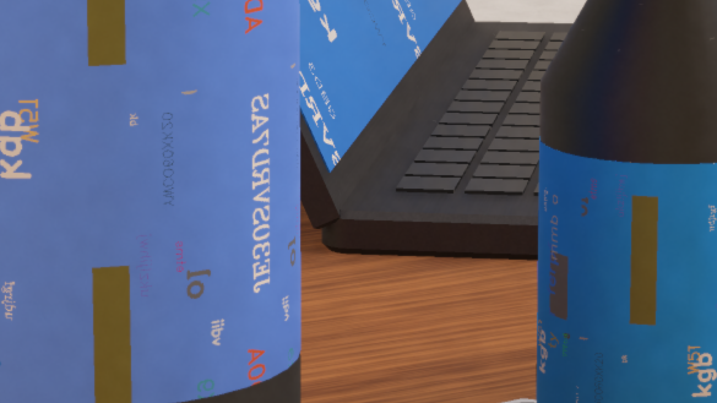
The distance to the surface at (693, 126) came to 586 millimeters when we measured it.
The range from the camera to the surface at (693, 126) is 586 millimeters.
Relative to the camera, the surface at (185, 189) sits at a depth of 534 millimeters.
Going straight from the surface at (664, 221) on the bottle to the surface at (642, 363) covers 25 millimeters.
